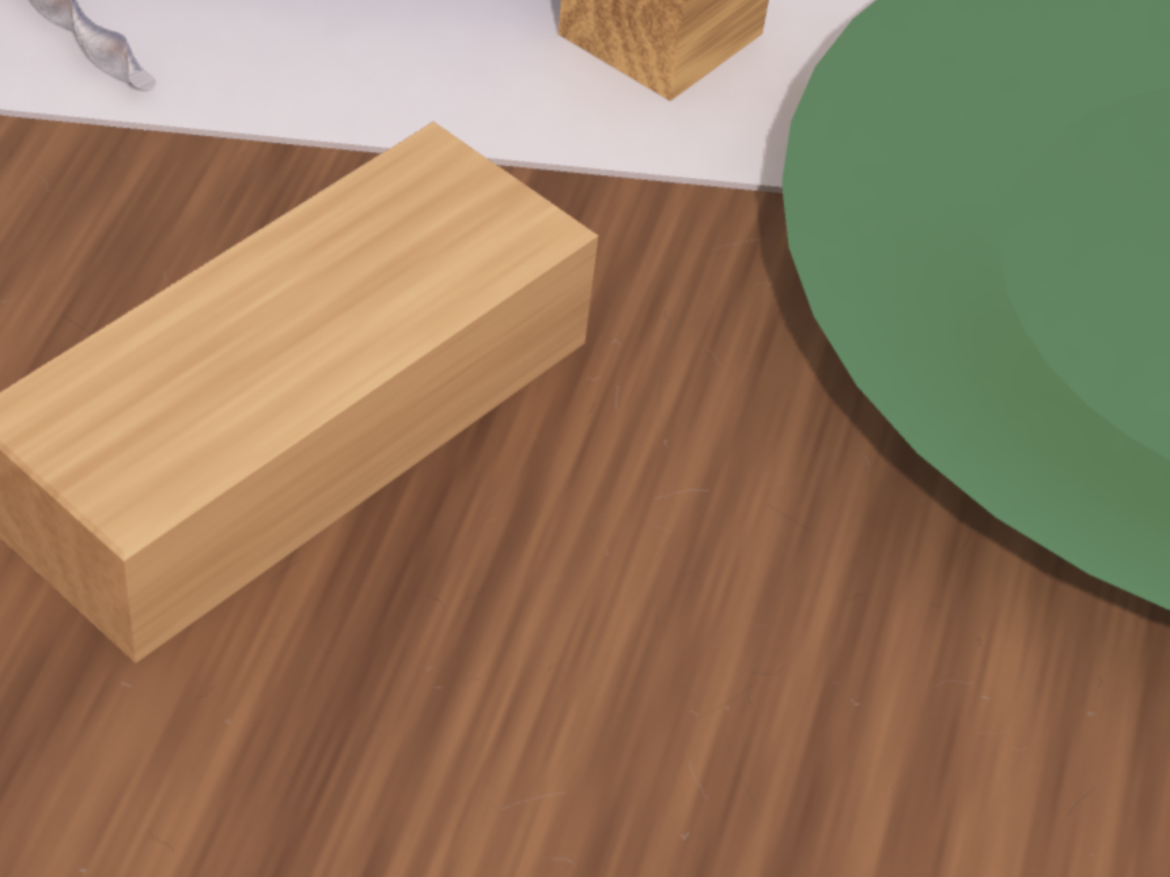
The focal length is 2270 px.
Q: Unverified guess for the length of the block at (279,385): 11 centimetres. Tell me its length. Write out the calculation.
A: Distance ~ 44.0 cm
Endpoints: (22, 558), (536, 192)
Apparent size = sqrt((536 - 22)**2 + (558 - 192)**2) = 631 px
Actual size = distance * apparent size / focal length = 44.0 * 631 / 2270 = 12.2 cm
